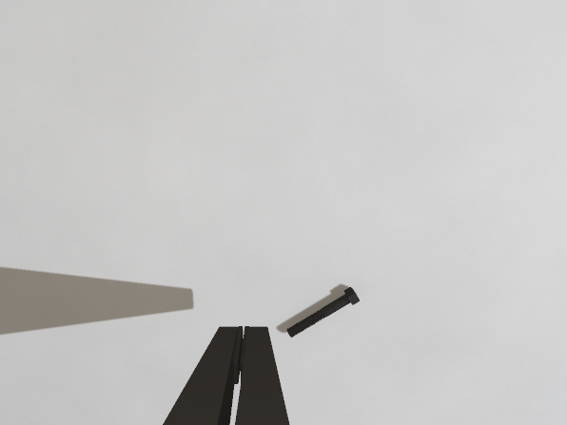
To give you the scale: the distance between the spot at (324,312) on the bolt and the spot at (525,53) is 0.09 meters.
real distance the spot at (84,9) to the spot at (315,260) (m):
0.09
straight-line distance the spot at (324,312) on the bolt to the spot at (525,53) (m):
0.09
